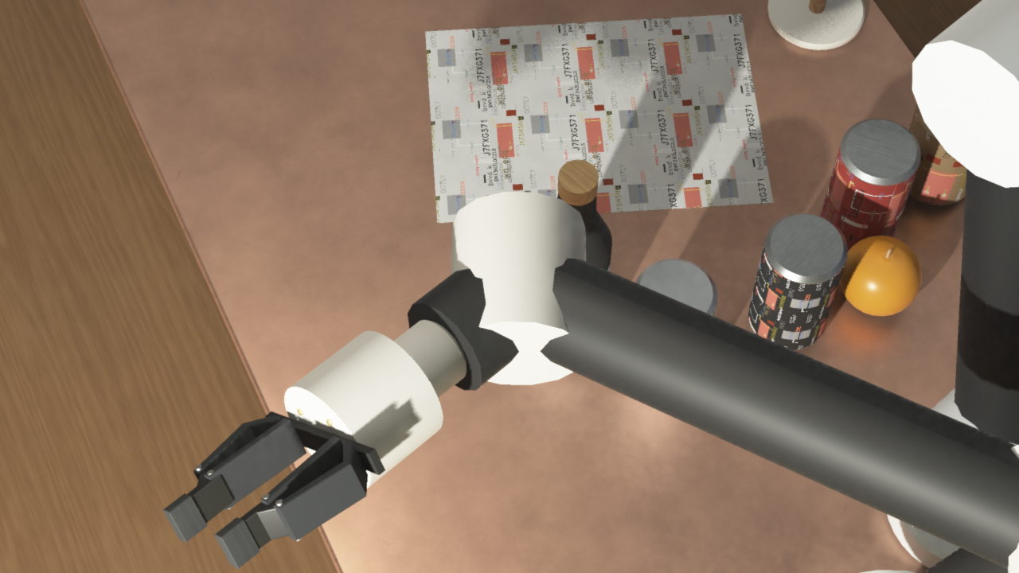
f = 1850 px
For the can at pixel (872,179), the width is 0.2 ft.
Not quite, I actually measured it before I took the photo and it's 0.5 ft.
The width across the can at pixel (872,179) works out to 0.5 ft.
